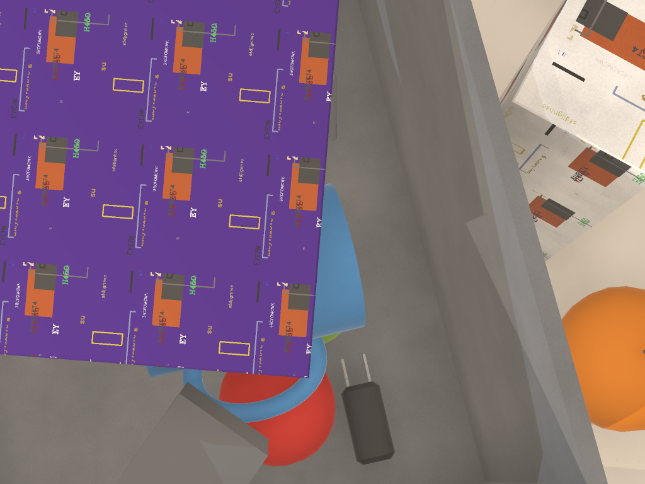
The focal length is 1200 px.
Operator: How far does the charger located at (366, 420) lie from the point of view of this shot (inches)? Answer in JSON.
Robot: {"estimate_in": 26.6}
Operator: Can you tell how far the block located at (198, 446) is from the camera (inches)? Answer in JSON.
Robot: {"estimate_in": 21.7}
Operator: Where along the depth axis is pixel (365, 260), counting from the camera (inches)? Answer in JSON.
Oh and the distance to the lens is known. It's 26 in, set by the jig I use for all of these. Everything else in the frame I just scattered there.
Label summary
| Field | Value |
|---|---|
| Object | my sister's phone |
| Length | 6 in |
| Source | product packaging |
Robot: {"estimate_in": 26}
